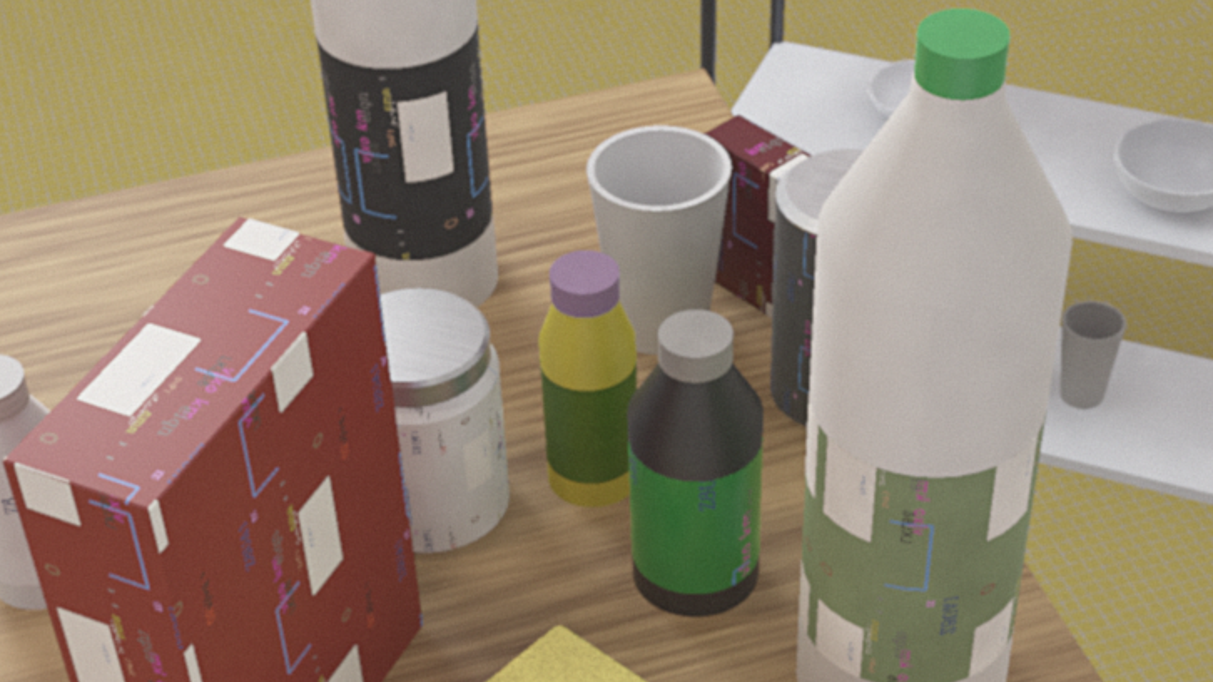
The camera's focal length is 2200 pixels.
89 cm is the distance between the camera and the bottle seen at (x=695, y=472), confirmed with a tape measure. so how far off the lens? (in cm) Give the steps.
Depth ≈ 89.0 cm (as stated)
Answer: 89.0 cm
